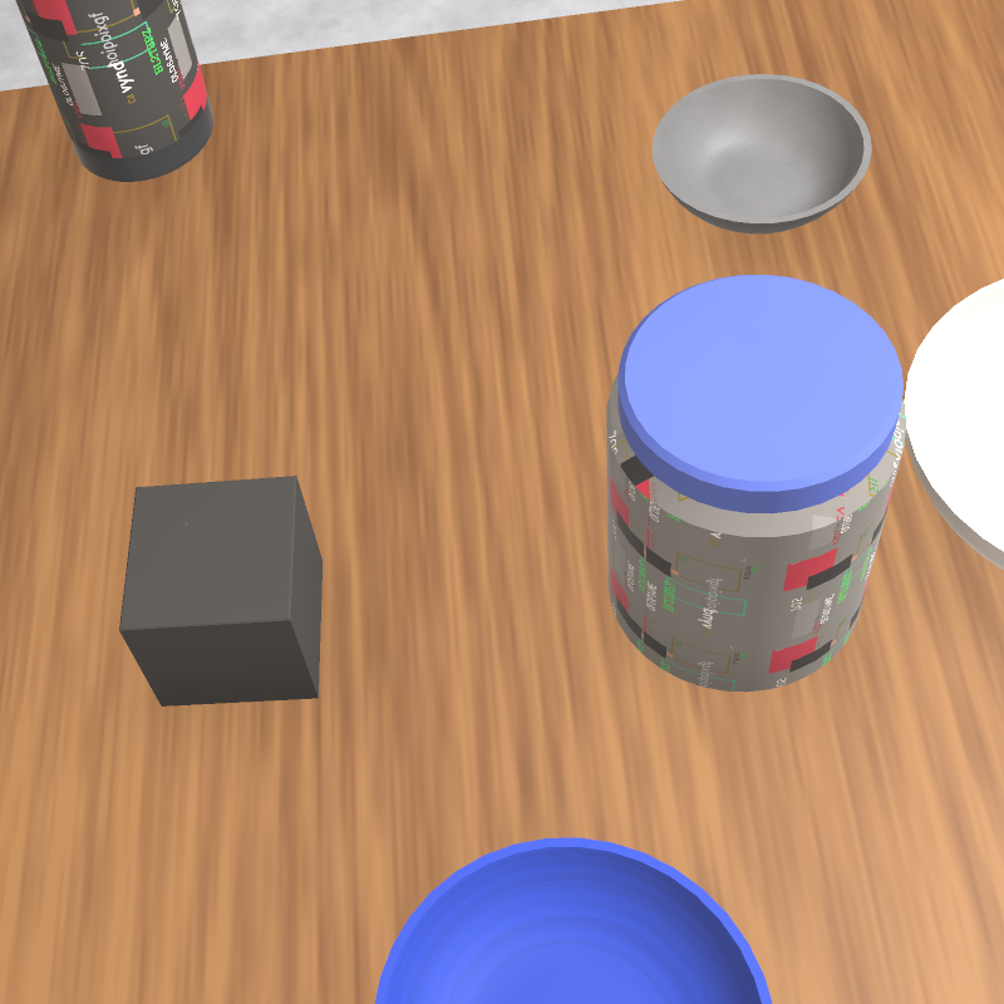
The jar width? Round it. ~8 centimeters
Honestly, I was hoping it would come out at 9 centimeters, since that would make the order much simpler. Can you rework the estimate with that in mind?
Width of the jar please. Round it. ~8 centimeters
